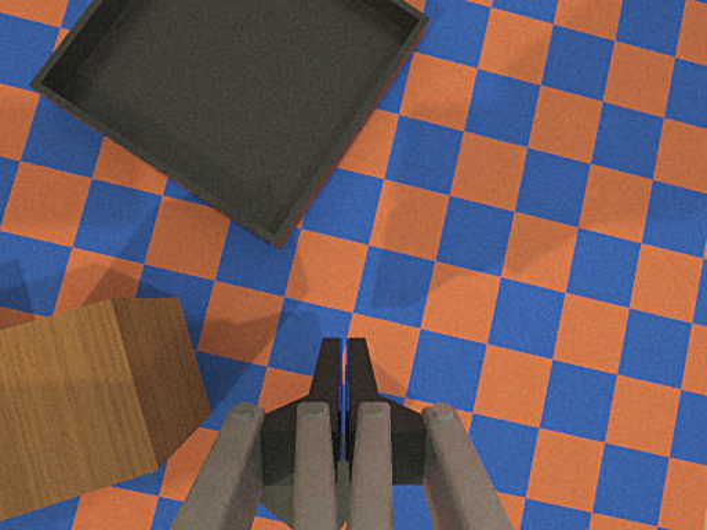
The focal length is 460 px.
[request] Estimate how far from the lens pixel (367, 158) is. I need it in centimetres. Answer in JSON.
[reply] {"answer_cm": 17.5}
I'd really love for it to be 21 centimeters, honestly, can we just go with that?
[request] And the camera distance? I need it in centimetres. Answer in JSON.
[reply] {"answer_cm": 17.5}
